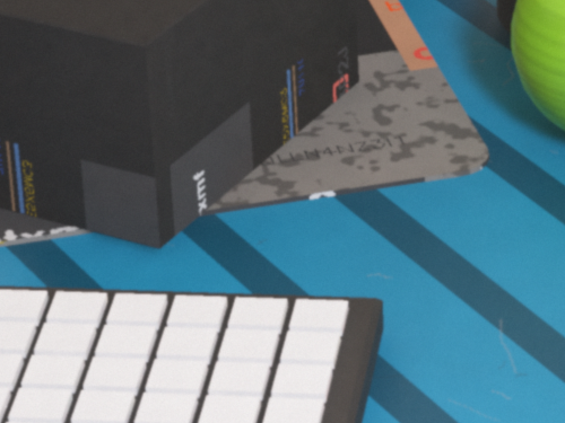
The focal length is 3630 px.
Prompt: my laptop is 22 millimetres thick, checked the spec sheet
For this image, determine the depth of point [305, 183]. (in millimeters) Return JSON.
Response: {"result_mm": 1222}

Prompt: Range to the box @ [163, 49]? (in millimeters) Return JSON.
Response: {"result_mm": 1160}

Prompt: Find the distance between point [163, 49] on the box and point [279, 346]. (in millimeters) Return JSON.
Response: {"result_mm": 114}

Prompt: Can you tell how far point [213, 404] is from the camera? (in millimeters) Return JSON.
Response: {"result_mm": 1075}

